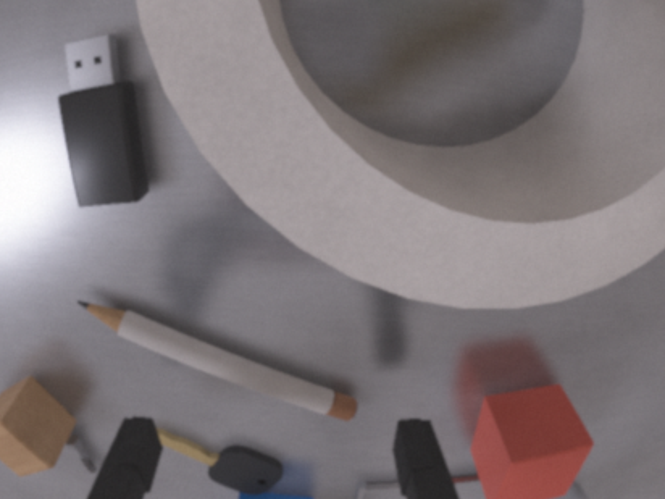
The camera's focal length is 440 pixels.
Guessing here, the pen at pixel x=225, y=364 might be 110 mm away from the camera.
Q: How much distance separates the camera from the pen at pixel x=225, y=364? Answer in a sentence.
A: The distance between the lens and the pen at pixel x=225, y=364 is 121 mm.
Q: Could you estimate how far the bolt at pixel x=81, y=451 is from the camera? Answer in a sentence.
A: The camera sees the bolt at pixel x=81, y=451 at a depth of 145 mm.
